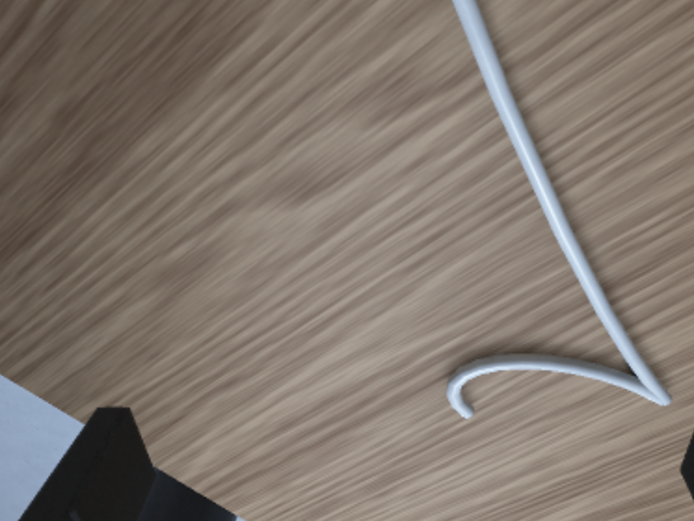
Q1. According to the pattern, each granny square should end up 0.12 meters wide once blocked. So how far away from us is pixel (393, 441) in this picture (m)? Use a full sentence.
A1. The range from the camera to pixel (393, 441) is 0.288 meters.

